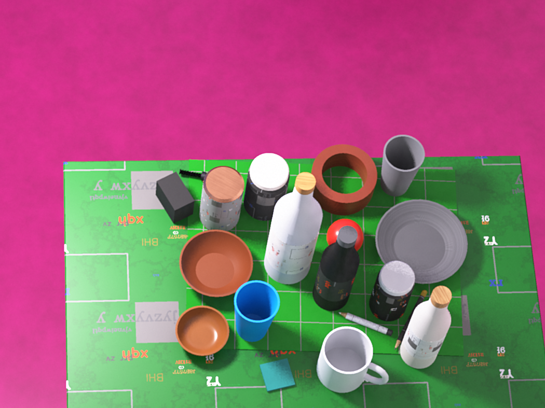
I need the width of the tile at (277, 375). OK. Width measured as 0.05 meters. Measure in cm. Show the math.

Physical size ≈ 5.0 cm (as stated)
So the width is 5.0 cm.
